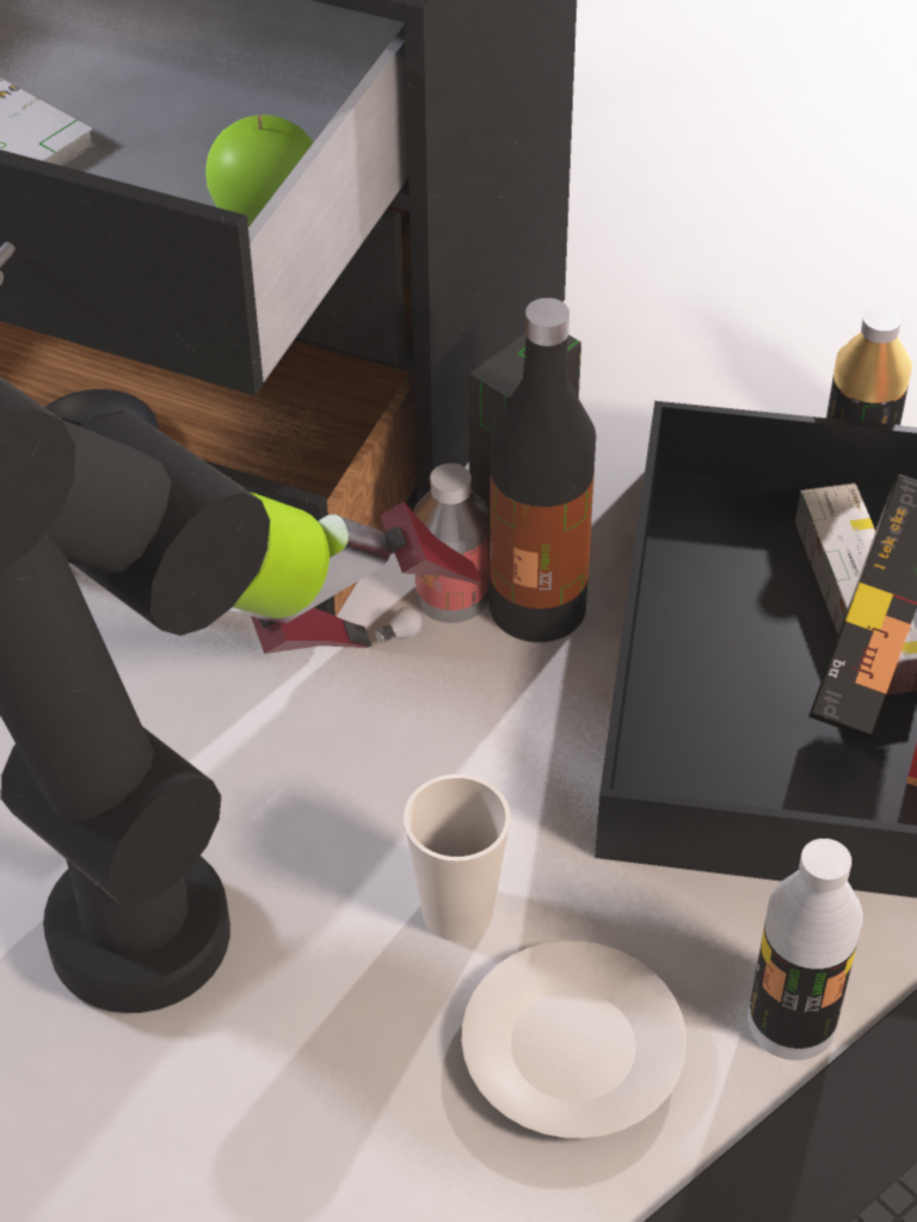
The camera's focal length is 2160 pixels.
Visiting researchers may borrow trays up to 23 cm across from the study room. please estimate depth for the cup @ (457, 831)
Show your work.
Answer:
Actual size: about 6.1 cm
Opposite edges: (411, 858), (503, 858)
Size in the image = 503 - 411 = 92 px
Depth = focal length * actual size / size in the image = 2160 * 6.1 / 92 = 143.2 cm
